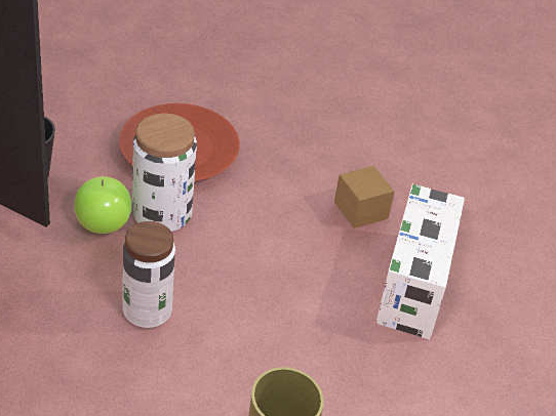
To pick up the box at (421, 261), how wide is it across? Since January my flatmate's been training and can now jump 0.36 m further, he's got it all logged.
0.07 m
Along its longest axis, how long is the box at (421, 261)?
0.19 m
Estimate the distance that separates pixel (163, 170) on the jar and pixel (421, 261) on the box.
0.34 m
